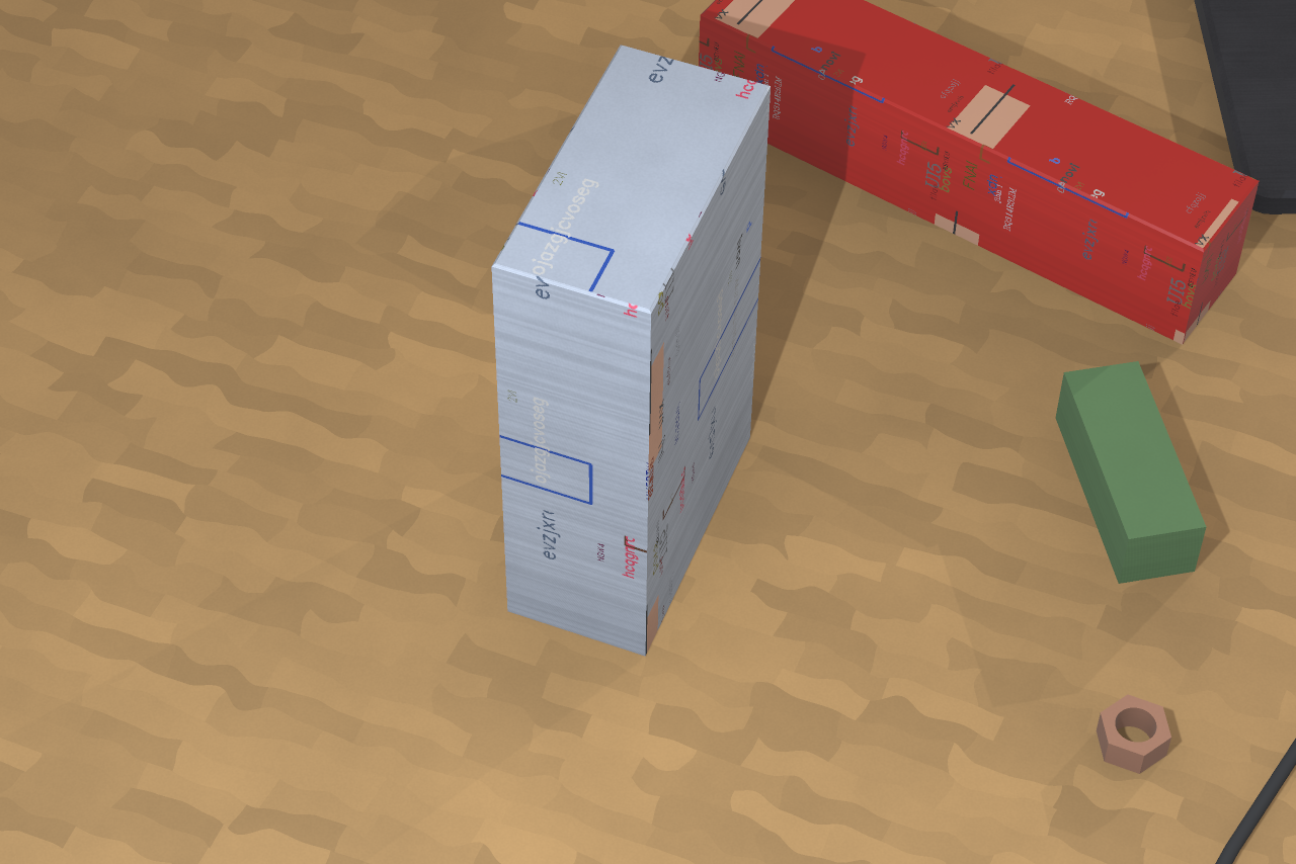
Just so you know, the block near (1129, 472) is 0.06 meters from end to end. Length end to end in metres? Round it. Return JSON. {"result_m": 0.06}
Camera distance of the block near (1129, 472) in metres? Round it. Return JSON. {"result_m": 0.75}
